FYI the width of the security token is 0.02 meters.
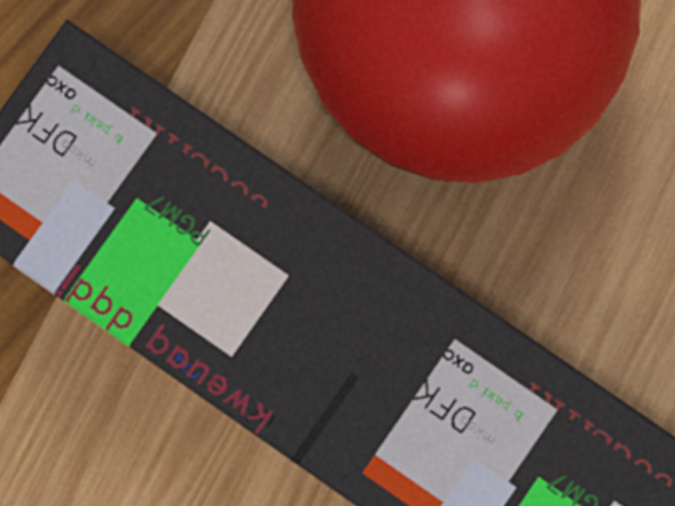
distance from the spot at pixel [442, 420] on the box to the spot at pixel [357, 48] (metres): 0.069
